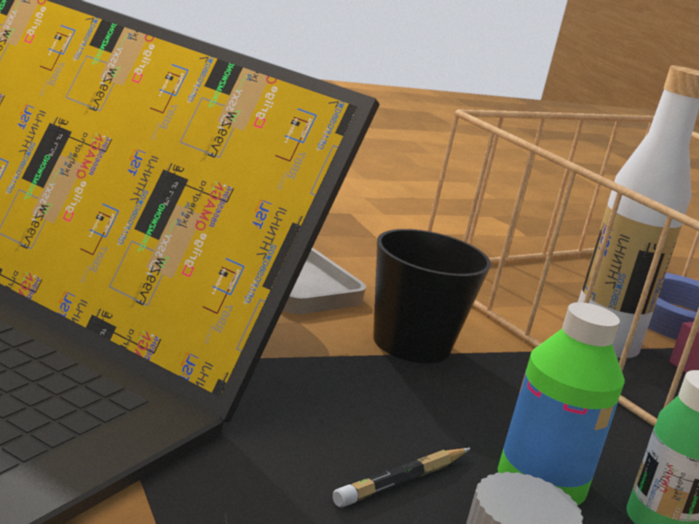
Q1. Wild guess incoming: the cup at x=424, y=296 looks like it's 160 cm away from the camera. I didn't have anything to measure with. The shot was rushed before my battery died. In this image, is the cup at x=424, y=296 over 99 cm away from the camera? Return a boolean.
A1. False

